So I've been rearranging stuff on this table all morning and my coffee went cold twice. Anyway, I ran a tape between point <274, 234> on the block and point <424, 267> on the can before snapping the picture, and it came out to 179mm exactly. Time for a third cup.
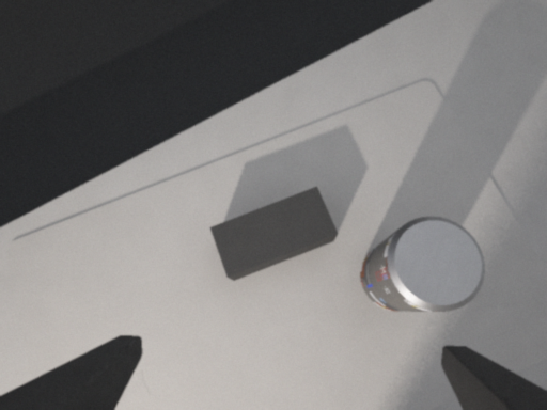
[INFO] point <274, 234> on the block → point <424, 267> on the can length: 179mm
